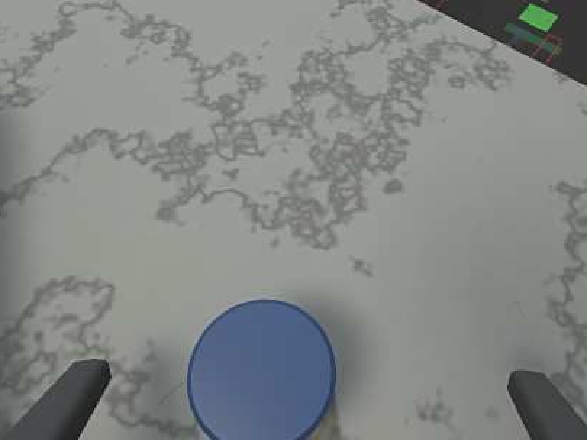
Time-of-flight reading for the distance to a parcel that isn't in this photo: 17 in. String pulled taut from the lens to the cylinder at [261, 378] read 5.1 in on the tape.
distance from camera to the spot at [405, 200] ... 7.5 in.
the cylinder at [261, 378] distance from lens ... 5.1 in.
